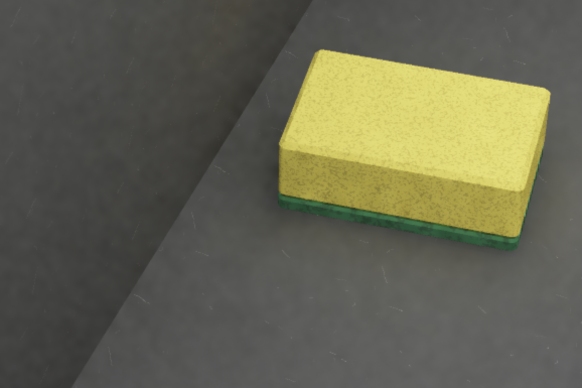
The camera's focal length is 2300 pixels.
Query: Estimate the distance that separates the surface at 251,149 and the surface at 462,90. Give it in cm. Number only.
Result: 9
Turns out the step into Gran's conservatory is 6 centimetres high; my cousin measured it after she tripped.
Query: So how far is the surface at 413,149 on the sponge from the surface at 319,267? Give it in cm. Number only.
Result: 5
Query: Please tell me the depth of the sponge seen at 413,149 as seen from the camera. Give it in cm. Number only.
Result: 84
